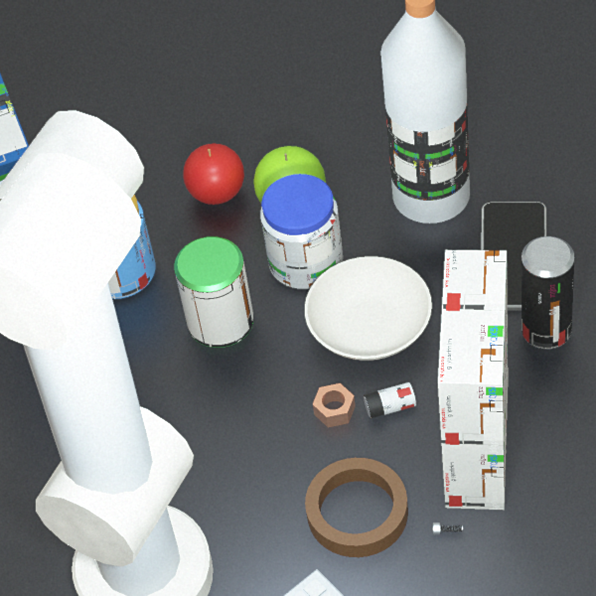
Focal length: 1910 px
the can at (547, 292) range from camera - 1.95 m
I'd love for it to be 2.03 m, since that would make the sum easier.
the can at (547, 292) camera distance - 1.95 m
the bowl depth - 2.09 m
